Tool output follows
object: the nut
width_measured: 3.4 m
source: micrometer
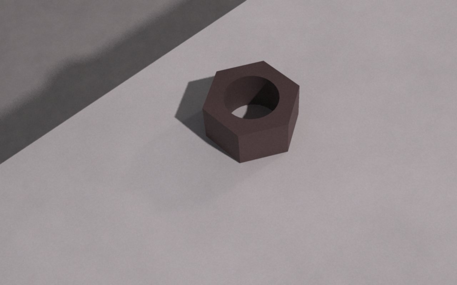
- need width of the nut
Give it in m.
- 3.4 m can't be right. It looks like about 0.043 m.
